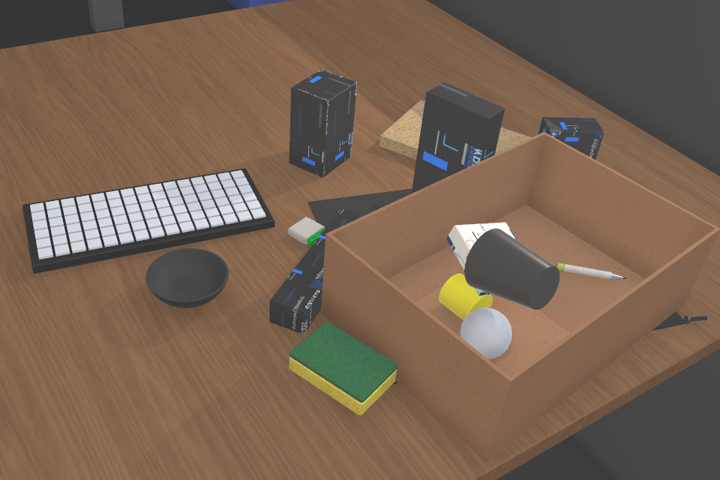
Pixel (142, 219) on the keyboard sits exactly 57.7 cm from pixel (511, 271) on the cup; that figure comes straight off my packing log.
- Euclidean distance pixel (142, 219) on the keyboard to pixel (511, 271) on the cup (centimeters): 57.7
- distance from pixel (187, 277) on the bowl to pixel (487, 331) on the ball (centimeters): 43.5
